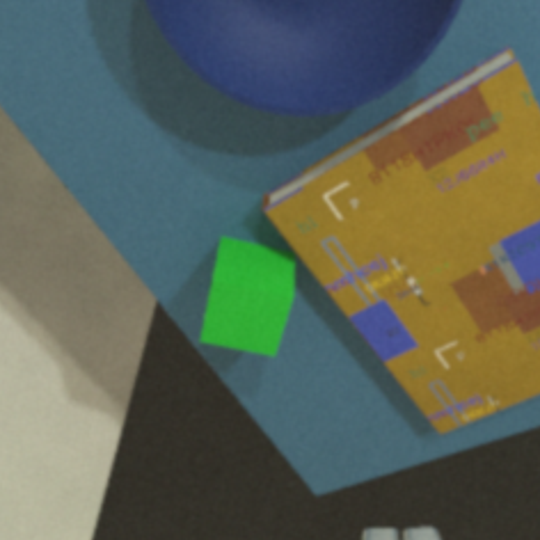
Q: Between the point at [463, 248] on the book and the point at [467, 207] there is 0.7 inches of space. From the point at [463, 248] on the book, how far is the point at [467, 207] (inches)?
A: Straight line: 0.7 inches.
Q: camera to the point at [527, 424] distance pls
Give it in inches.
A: The depth is 13.6 inches.
